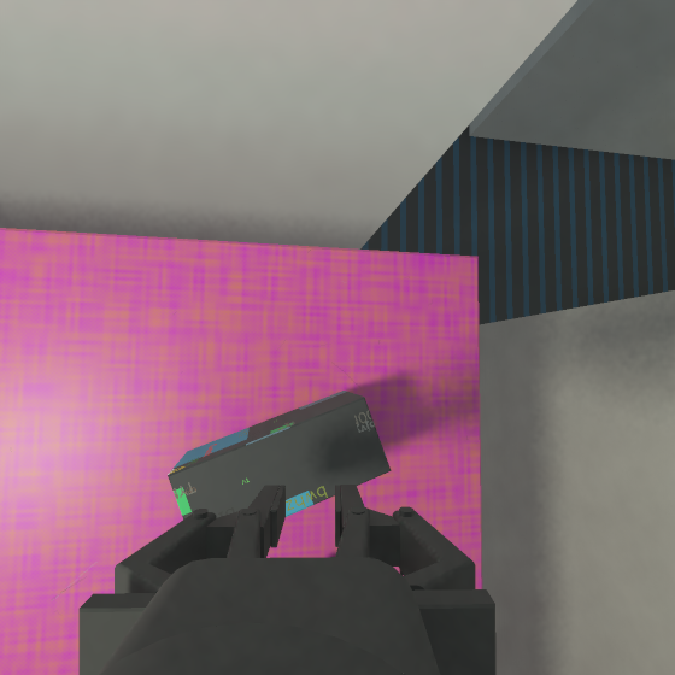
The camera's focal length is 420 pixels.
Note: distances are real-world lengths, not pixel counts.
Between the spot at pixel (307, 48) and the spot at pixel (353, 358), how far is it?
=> 18.6 cm
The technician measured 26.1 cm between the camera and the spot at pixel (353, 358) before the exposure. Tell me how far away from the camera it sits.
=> 26.1 cm
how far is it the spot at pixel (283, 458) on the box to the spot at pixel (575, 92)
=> 126.7 cm
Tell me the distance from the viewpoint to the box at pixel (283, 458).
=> 19.7 cm
